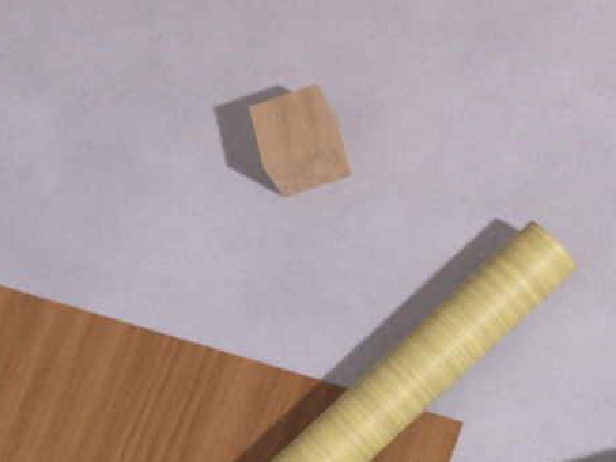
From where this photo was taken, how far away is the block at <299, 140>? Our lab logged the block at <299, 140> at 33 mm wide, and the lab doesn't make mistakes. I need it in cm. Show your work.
Actual size ≈ 3.3 cm (given)
Opposite edges: (260, 153), (337, 128)
Apparent size = sqrt((337 - 260)^2 + (153 - 128)^2) = 81 px
Focal length ≈ 1640 px
Distance from the camera = focal length * actual size / apparent size = 1640 * 3.3 / 81 = 66.8 cm
